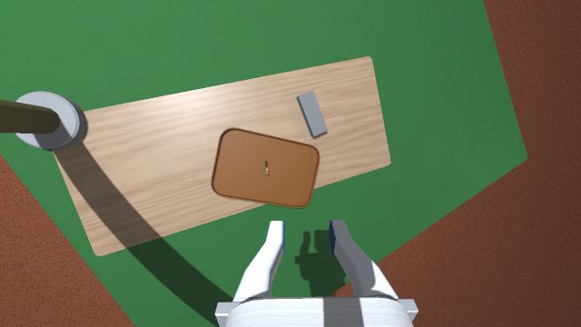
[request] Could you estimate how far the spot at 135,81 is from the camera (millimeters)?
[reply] The spot at 135,81 sits about 376 mm away.
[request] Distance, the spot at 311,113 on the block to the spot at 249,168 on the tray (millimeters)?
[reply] Just about 168 mm.
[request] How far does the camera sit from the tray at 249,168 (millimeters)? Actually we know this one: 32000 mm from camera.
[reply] It looks closer to 430 mm, so I'd double-check that 32000 mm.
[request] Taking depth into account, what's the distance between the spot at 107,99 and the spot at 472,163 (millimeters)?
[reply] 828 mm
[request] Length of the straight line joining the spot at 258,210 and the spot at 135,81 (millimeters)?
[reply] The distance is about 325 mm.
